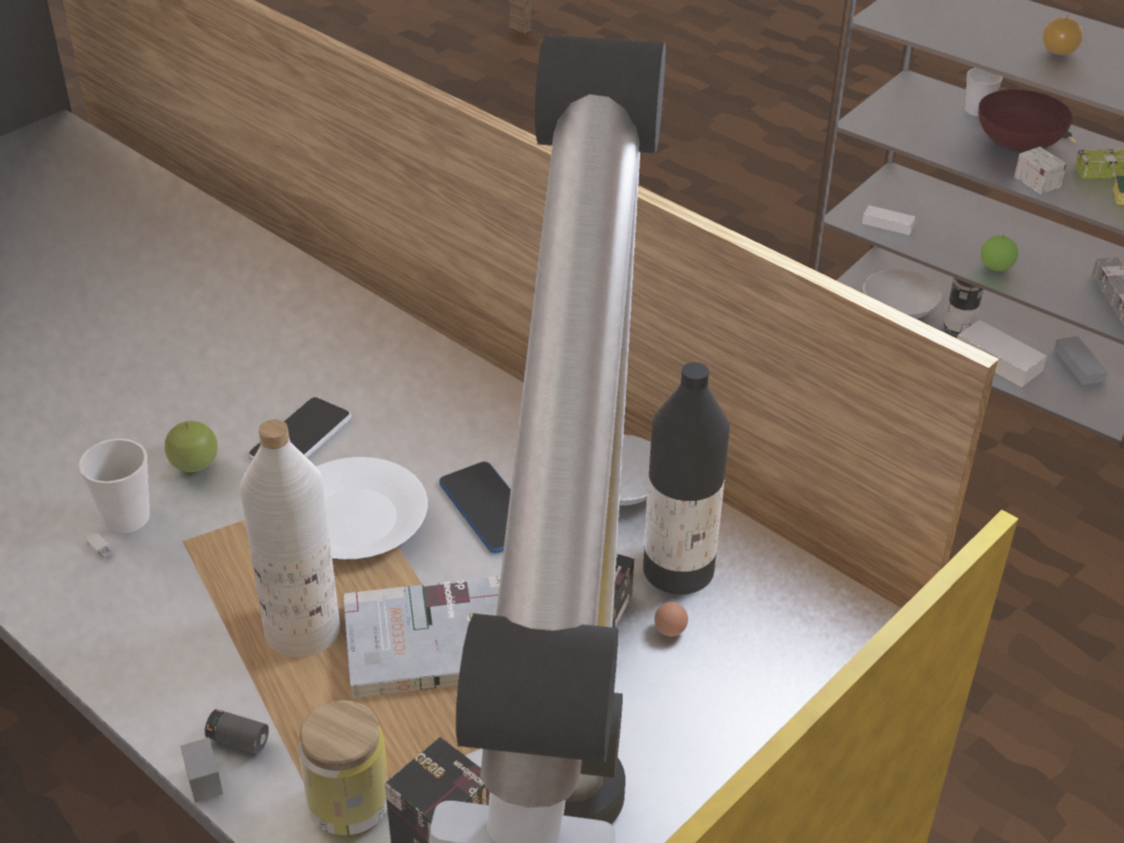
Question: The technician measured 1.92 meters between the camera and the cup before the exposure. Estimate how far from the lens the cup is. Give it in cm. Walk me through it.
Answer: Distance from the camera = 192.0 cm (from the question)
Answer: 192.0 cm
